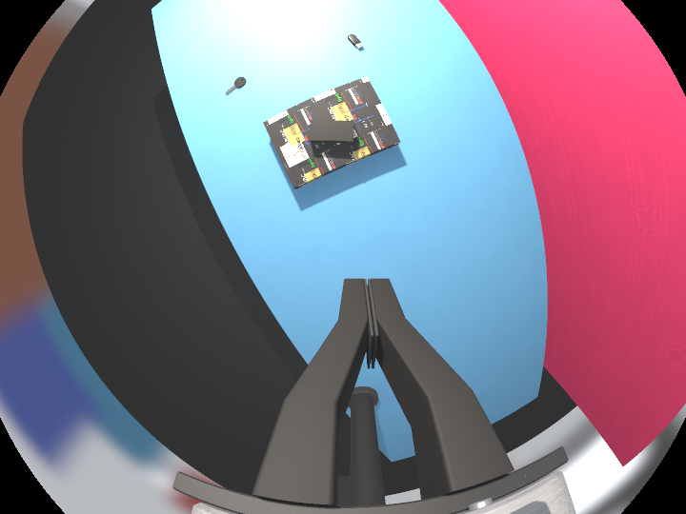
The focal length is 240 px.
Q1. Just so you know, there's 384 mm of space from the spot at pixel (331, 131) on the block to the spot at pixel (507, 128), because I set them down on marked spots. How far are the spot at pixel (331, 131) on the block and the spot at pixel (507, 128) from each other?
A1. 384 mm

